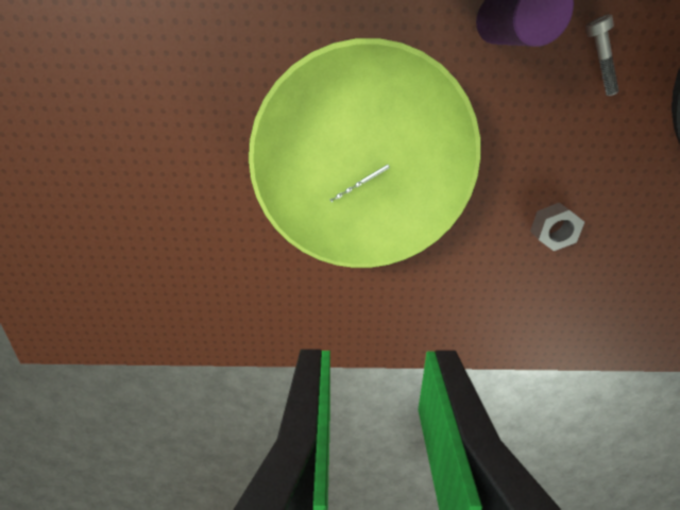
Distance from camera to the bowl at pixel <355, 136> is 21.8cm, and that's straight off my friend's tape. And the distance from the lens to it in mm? 218
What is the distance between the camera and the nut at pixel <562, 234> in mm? 244
